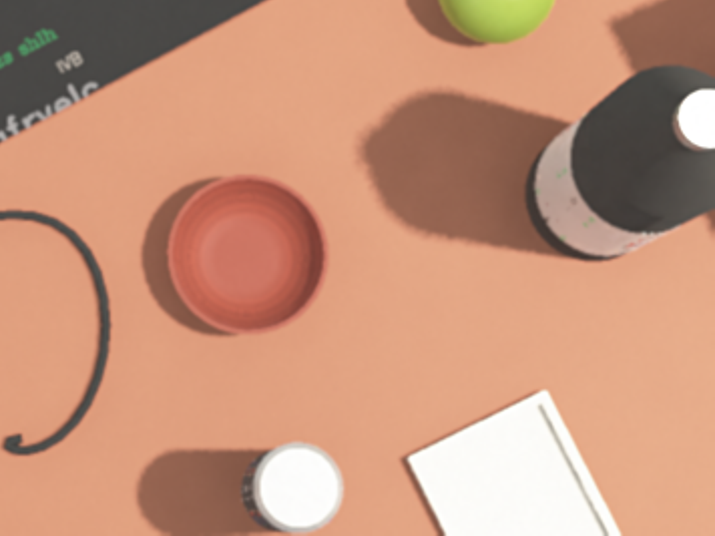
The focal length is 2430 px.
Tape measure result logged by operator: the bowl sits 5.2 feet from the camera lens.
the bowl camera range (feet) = 5.2
